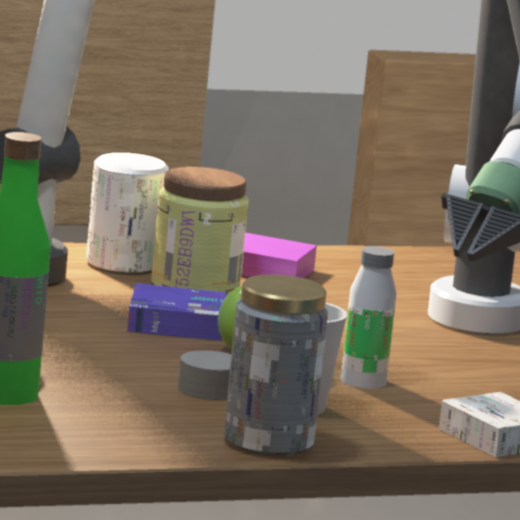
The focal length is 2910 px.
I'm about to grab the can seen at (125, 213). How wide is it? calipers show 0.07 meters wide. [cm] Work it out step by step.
Actual size = 7.0 cm (your figure)
There's nothing to calculate: the width is 7.0 cm.
